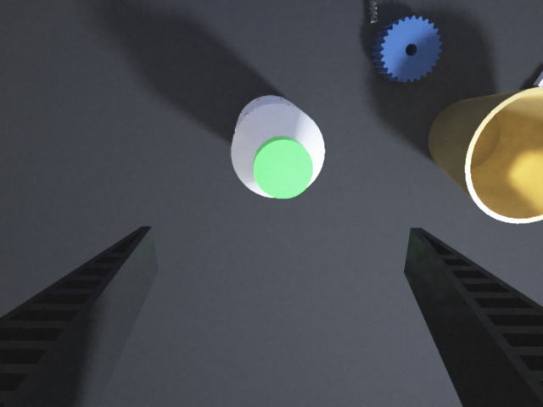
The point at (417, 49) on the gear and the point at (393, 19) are 3.4 cm apart.
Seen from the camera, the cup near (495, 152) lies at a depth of 34.1 cm.
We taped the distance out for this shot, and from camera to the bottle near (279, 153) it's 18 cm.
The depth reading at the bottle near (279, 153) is 18 cm.
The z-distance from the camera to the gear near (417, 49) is 27 cm.
